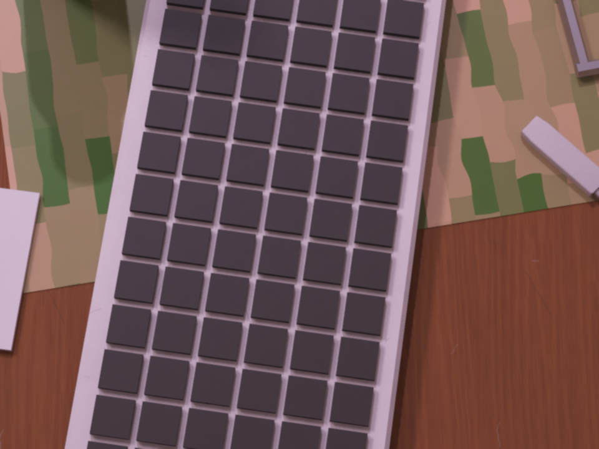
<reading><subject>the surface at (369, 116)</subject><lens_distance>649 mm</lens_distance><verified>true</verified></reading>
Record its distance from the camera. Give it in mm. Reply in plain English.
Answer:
Depth: 649 mm.
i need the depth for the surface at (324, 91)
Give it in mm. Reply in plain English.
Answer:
It's 652 mm away.
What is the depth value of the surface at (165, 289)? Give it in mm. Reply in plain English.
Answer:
Depth: 626 mm.
